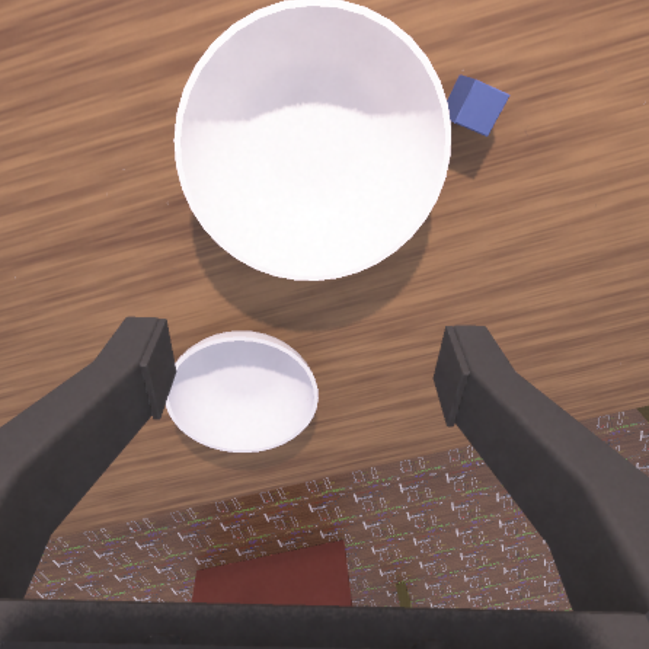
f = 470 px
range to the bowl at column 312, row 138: 0.27m
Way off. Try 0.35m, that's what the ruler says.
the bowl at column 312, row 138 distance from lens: 0.35m
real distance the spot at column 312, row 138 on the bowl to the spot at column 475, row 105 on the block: 0.12m
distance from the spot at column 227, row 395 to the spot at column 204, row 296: 0.11m
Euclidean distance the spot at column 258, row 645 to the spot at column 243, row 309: 0.37m
